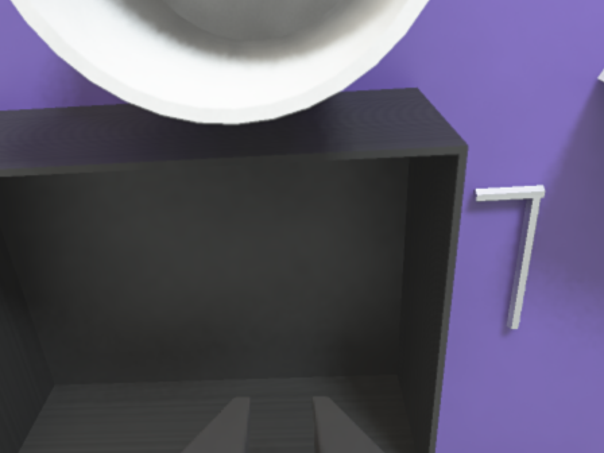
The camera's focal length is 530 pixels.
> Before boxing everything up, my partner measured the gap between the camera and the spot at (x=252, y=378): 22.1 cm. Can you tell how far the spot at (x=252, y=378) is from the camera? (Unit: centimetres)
22.1 cm
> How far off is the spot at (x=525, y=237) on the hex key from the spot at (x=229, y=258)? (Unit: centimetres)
10.5 cm
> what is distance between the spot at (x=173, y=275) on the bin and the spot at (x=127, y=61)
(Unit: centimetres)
11.1 cm
